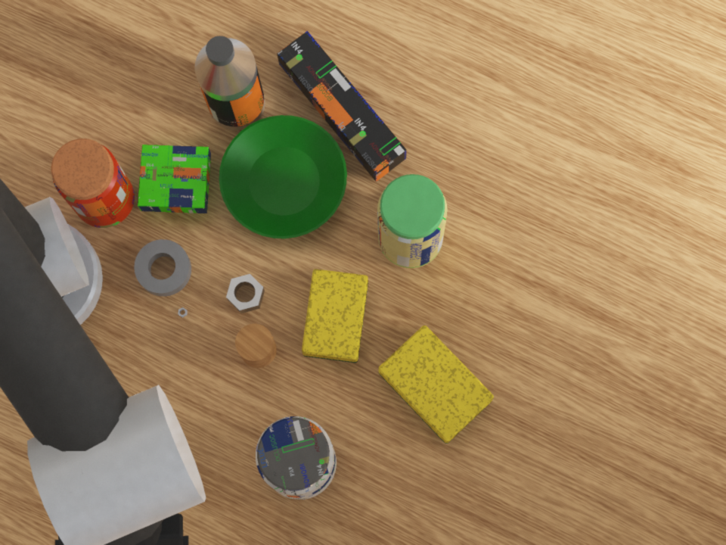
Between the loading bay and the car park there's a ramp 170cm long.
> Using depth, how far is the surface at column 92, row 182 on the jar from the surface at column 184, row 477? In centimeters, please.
About 50.7cm
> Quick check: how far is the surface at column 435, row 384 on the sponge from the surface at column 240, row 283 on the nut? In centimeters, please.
About 25.5cm
